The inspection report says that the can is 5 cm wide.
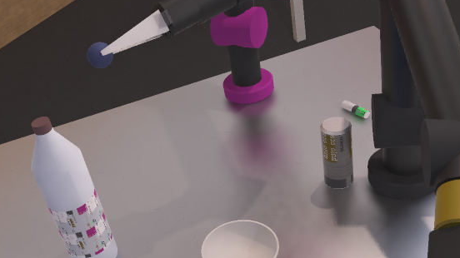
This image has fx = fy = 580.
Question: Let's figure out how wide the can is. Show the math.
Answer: Actual span = 5.0 cm, as given
Answer: 5.0 cm
